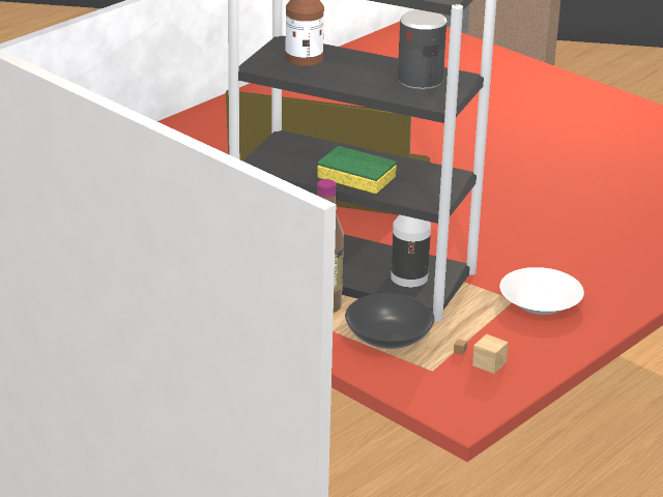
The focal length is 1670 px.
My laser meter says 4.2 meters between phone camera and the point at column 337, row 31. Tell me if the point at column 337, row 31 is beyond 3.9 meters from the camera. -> Yes.
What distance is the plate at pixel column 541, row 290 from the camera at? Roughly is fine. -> Approx. 3.2 meters.
